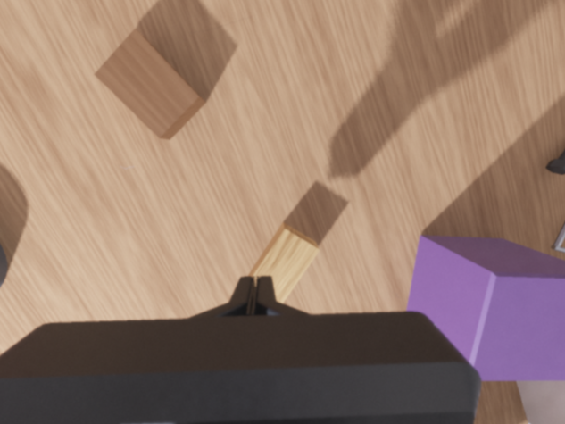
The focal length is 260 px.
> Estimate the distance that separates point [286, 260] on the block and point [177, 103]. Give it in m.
0.094
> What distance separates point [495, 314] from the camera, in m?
0.109
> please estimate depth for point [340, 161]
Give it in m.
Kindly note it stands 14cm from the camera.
0.14
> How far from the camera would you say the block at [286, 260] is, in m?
0.136
